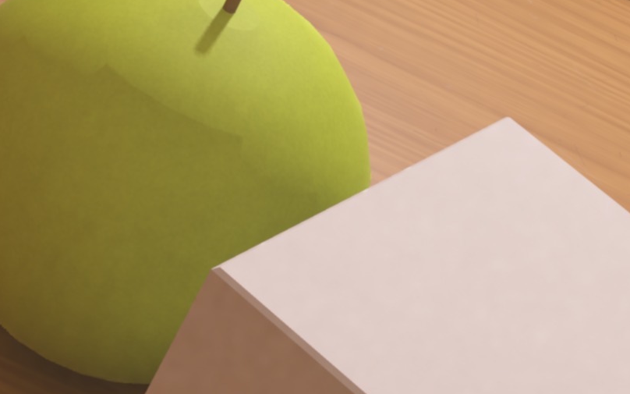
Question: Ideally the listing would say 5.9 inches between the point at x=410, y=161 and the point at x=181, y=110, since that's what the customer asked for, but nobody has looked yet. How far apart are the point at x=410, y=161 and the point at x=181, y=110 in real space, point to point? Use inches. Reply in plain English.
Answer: I'd say 6.3 inches.

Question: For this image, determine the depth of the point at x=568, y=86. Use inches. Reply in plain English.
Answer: About 24 inches.

